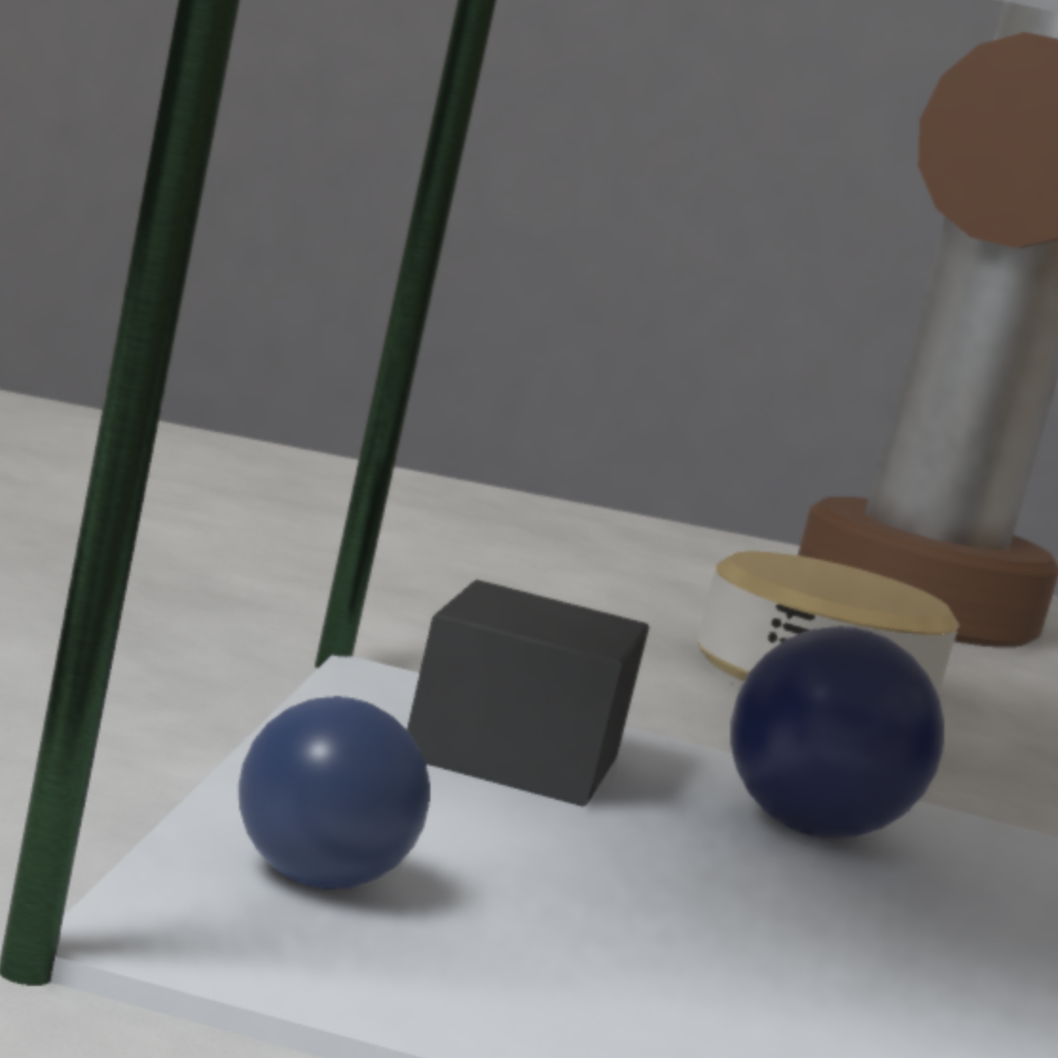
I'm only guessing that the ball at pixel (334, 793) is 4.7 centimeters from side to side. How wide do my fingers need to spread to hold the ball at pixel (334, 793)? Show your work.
Depth ~ 61.1 cm
Edge pixels: (266, 725), (401, 860)
Size in the image = sqrt((401 - 266)**2 + (860 - 725)**2) = 191 px
Focal length ~ 2790 px
True size = depth * size in the image / focal length = 61.1 * 191 / 2790 = 4.2 cm
